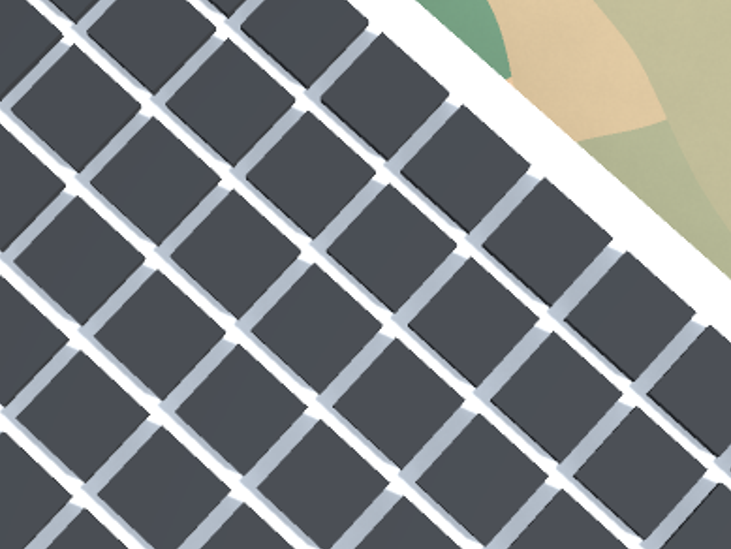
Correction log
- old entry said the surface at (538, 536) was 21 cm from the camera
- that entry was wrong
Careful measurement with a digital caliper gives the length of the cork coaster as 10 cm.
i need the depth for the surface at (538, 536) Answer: 31.2 cm
